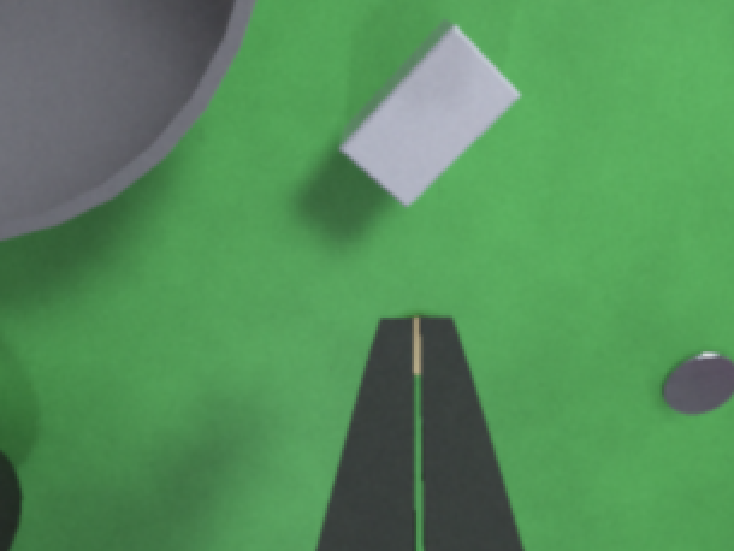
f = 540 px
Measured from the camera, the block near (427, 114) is 118 millimeters away.
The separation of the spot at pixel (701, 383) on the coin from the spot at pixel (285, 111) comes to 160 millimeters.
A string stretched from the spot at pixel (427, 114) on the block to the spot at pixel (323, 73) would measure 34 millimeters.
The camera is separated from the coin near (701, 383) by 178 millimeters.
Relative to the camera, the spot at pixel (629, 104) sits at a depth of 136 millimeters.
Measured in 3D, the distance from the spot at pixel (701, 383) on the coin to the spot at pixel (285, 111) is 160 millimeters.
